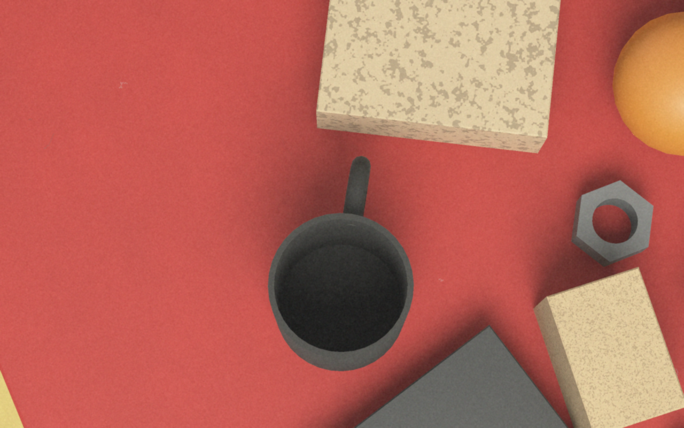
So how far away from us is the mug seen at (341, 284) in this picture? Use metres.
0.887 metres

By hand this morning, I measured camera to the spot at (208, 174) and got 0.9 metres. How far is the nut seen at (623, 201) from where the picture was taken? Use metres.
0.881 metres

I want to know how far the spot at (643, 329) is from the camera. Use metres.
0.827 metres

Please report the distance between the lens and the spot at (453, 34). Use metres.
0.869 metres

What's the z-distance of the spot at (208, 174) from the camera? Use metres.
0.9 metres

